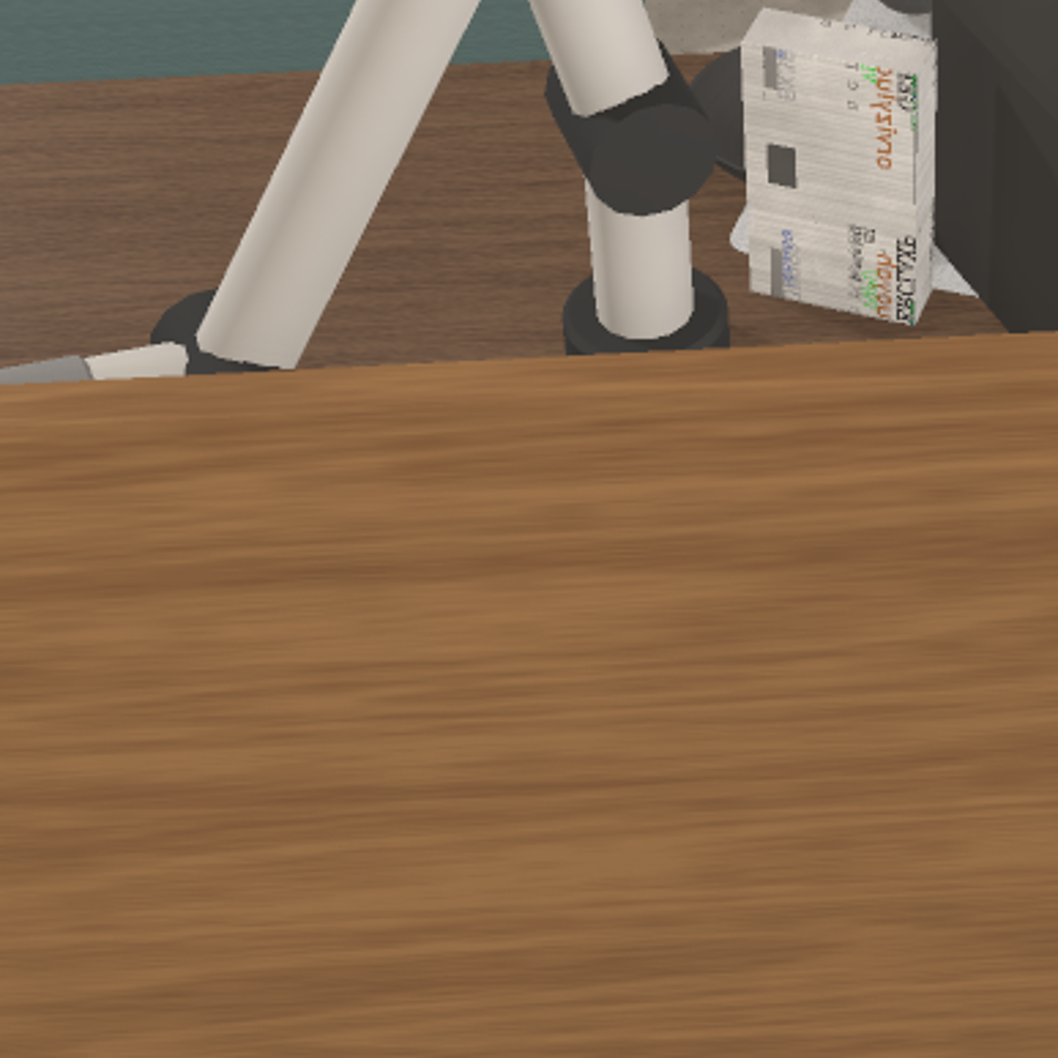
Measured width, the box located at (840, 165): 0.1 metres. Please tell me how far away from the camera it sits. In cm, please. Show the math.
True span: about 10.0 cm (given)
Endpoints: (748, 165), (934, 168)
Span in the image = sqrt((934 - 748)^2 + (168 - 165)^2) = 186 px
Focal length: about 2820 px
Distance from the camera = focal length * true span / span in the image = 2820 * 10.0 / 186 = 151.6 cm
